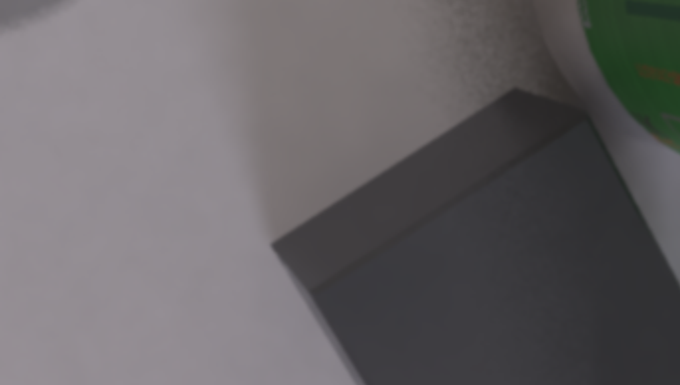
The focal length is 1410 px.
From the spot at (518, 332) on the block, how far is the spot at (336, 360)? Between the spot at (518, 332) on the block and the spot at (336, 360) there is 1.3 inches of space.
1.3 inches.
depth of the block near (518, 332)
6.7 inches.
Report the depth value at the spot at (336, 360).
7.7 inches.
